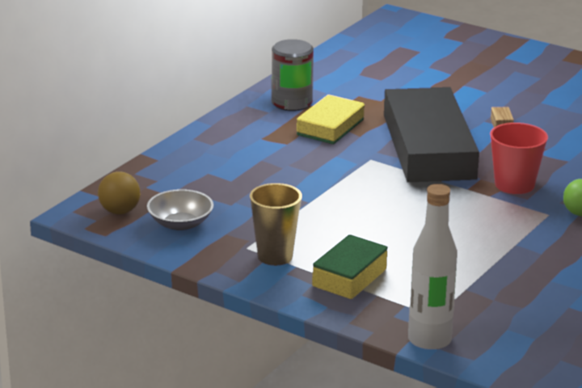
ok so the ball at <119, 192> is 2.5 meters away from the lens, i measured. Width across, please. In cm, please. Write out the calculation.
Distance from the camera ≈ 250.0 cm, as given
Opposite edges: (104, 178), (133, 207)
Span in the image = √((133 - 104)² + (207 - 178)²) = 41 px
Focal length ≈ 1620 px
True span = distance from the camera × span in the image / focal length = 250.0 × 41 / 1620 = 6.3 cm
